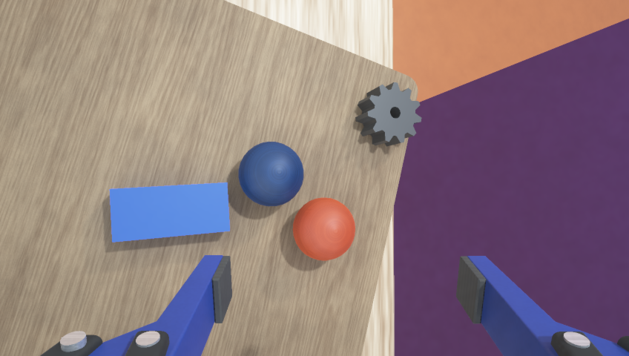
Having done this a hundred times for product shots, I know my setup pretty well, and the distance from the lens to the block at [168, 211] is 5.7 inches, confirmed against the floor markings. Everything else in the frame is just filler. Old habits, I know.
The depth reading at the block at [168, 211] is 5.7 inches.
